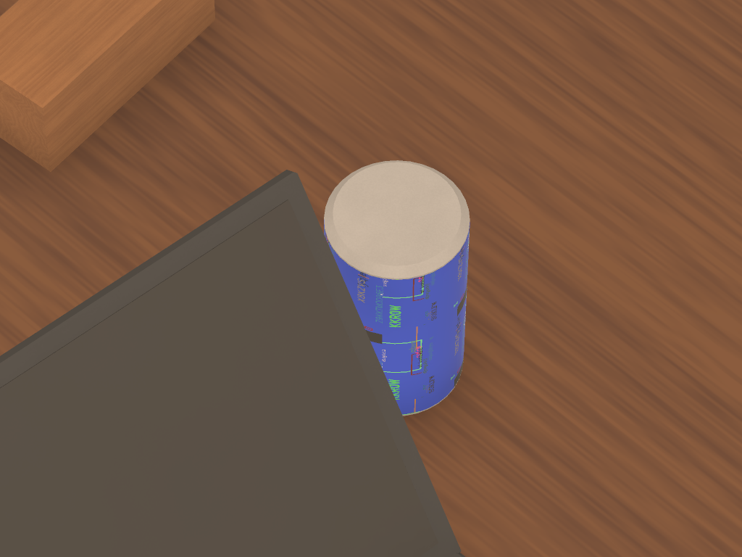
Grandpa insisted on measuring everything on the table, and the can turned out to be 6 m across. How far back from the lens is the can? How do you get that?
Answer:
6 m can't be right, so I'll go by the picture.
Physical size ≈ 5.6 cm
Endpoints: (355, 305), (467, 256)
Size in the image = √((467 − 355)² + (305 − 256)²) = 122 px
Focal length ≈ 3330 px
Distance = focal length × physical size / size in the image = 3330 × 5.6 / 122 = 152.9 cm
